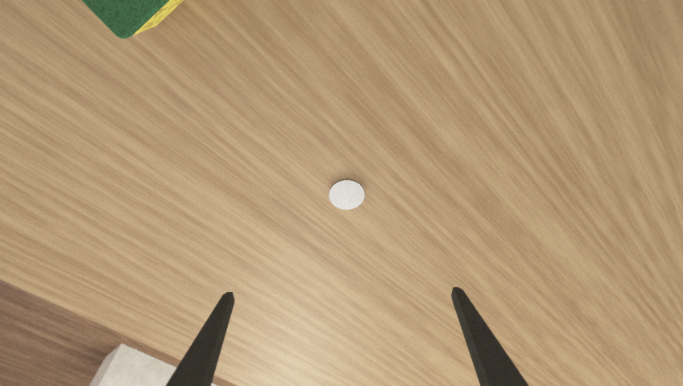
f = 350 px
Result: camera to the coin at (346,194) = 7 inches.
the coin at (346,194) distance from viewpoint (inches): 7
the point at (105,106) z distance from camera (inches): 6
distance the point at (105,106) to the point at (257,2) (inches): 3
